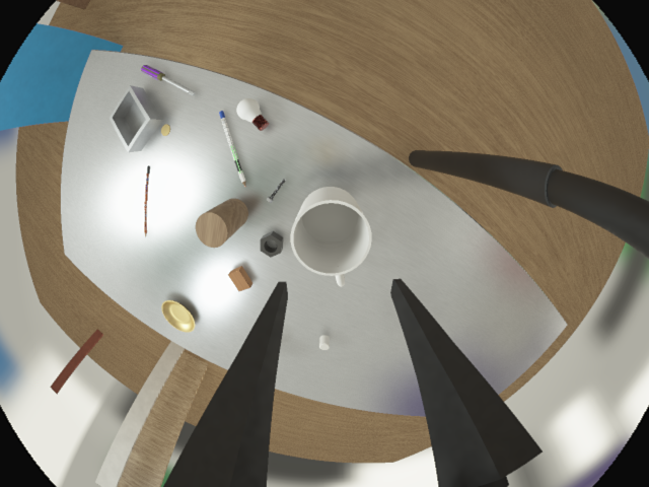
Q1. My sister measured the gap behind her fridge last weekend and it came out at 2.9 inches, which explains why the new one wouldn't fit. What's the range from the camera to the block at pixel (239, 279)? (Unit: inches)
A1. ~13.8 inches.

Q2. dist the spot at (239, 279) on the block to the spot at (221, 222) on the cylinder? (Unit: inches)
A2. ~5.4 inches.

